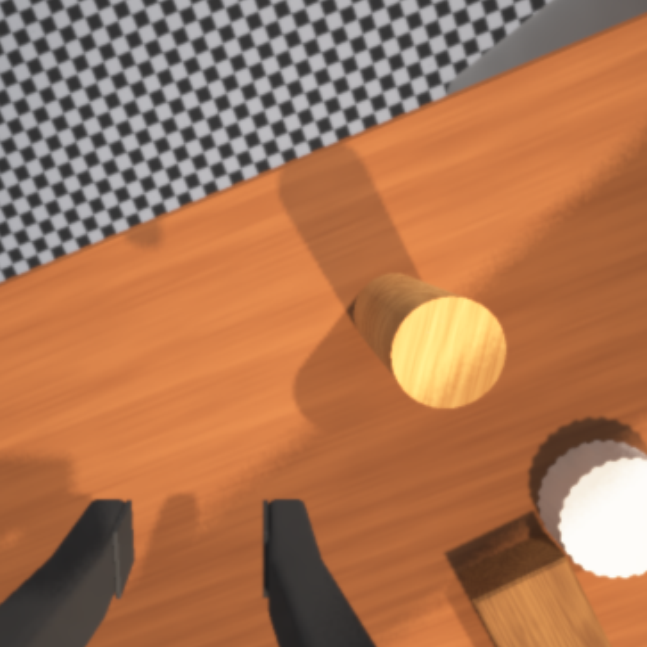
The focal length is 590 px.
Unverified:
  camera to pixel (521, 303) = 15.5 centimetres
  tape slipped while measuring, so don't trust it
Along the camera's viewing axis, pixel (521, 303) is 27.1 centimetres out.
